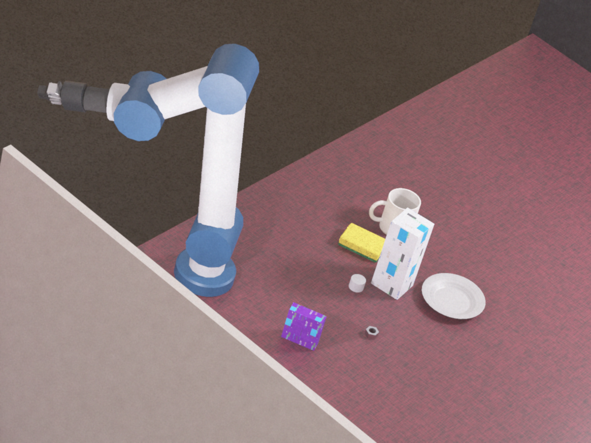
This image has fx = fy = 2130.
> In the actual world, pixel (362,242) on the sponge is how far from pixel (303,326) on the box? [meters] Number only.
0.4
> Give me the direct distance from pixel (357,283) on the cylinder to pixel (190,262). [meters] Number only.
0.4
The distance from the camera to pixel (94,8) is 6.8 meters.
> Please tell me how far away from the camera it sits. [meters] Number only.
6.8
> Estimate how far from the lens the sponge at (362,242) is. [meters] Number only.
4.8
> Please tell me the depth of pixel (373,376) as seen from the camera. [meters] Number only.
4.5
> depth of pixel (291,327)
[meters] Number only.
4.5
